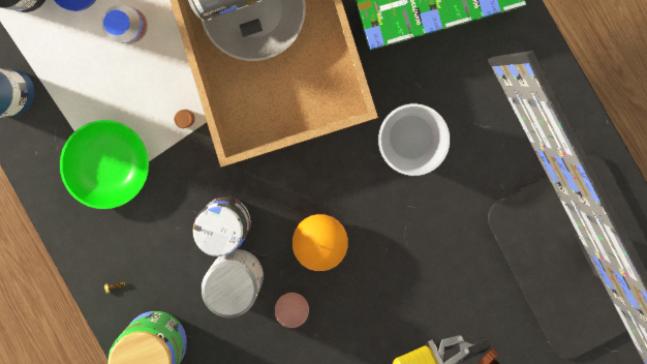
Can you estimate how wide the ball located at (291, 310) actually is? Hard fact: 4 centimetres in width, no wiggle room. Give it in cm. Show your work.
Actual span ≈ 4.0 cm (given)
So the width is 4.0 cm.
